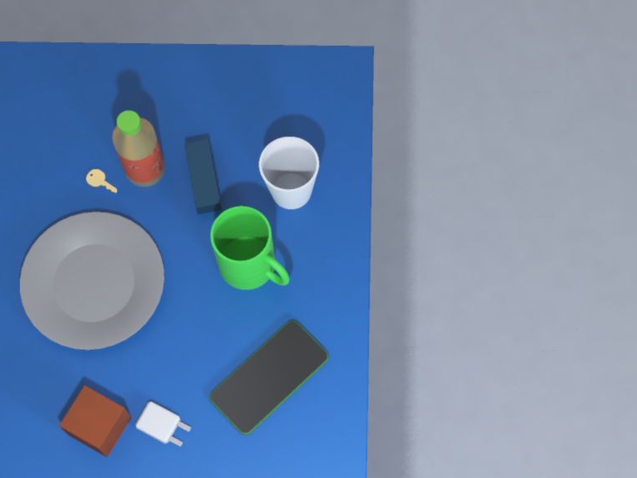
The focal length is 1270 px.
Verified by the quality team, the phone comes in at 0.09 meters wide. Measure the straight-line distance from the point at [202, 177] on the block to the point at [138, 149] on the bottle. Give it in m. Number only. 0.14
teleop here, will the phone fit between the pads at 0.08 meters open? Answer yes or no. No.
